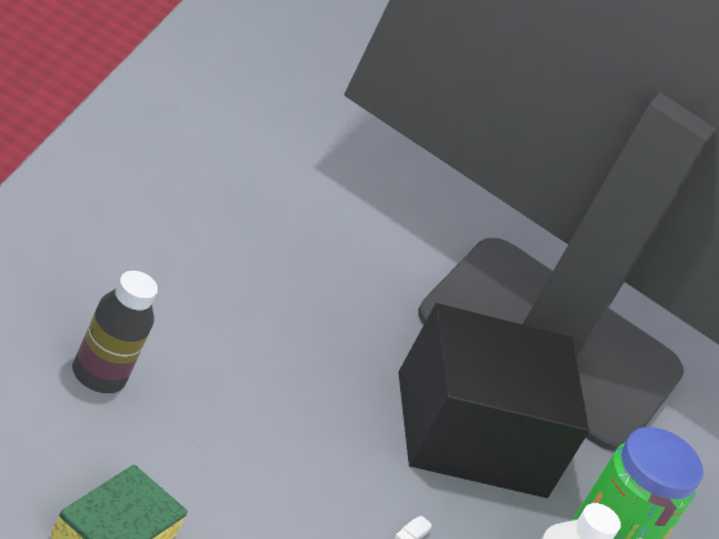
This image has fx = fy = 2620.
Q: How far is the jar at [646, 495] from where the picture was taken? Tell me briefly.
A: Roughly 2 m from the viewpoint.
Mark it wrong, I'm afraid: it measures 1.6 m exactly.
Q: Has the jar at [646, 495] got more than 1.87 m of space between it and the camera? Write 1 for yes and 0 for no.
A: 0
